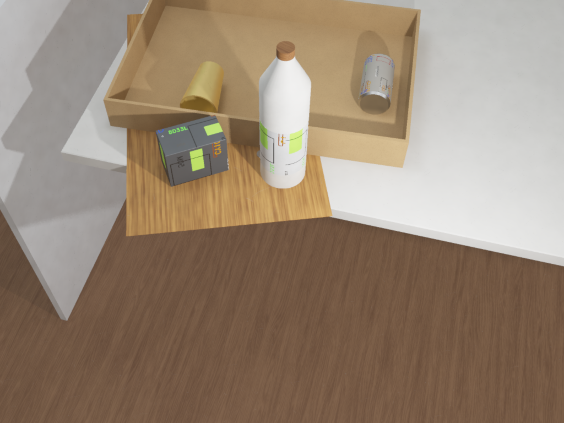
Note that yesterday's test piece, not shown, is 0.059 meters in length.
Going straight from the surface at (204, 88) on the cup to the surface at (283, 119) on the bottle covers 0.273 meters.
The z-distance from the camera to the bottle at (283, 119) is 1.151 meters.
